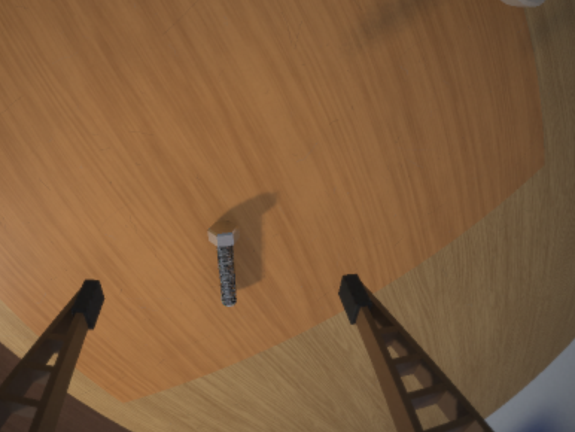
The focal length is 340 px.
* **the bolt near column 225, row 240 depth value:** 18.6 cm
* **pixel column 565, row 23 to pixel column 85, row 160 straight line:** 39.8 cm
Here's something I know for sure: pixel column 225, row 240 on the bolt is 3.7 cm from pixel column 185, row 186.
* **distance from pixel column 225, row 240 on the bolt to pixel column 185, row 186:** 3.7 cm
